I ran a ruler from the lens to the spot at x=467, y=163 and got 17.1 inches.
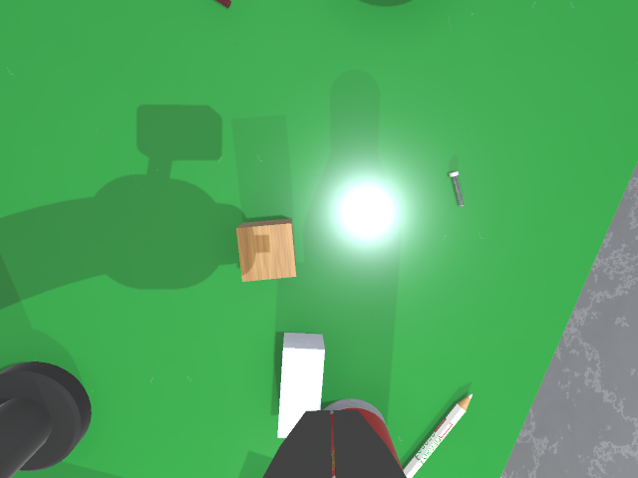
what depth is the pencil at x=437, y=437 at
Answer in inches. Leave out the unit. 18.3
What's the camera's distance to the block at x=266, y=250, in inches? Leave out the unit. 15
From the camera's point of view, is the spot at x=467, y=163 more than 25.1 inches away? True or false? false
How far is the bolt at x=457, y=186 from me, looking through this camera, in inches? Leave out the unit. 16.9
